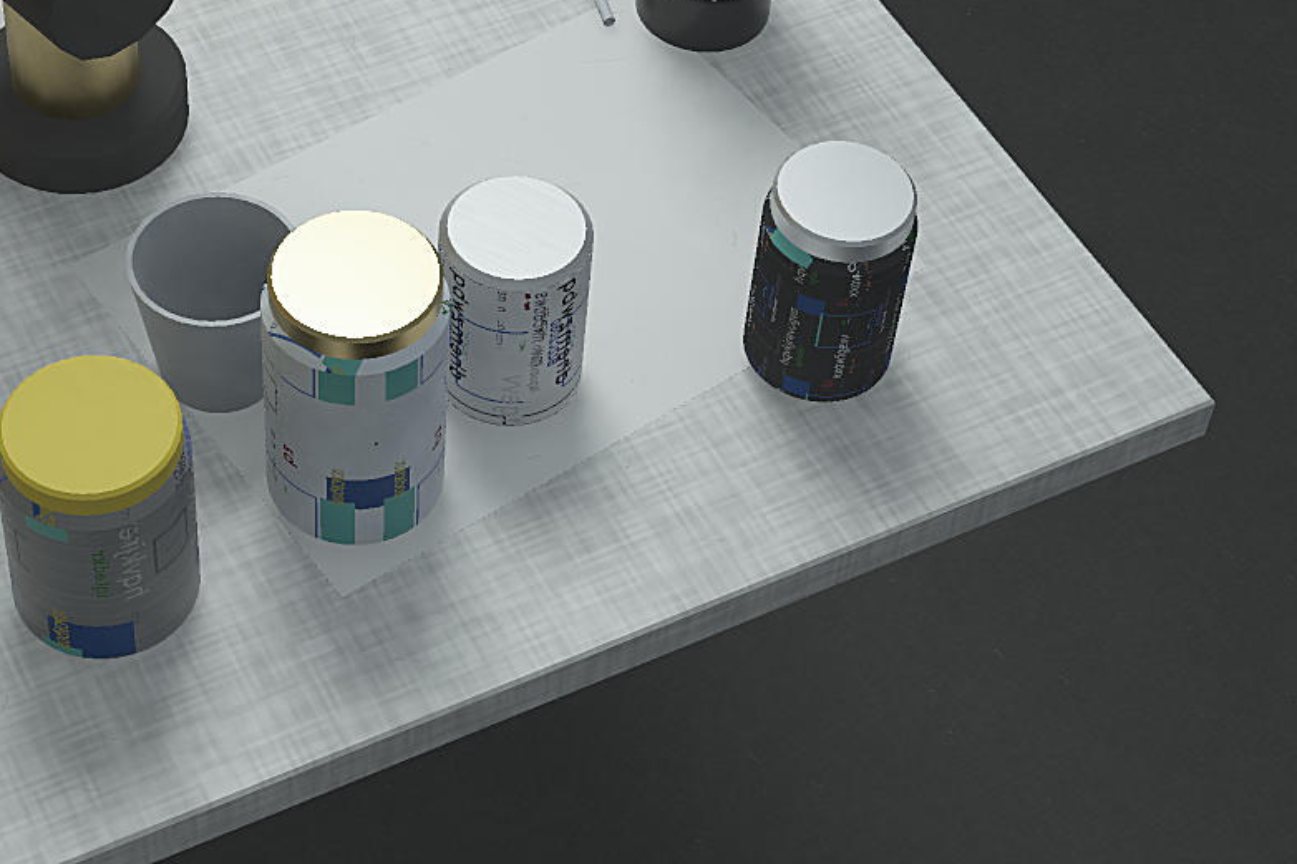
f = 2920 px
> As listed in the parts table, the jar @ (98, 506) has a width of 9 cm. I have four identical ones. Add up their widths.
36 cm.
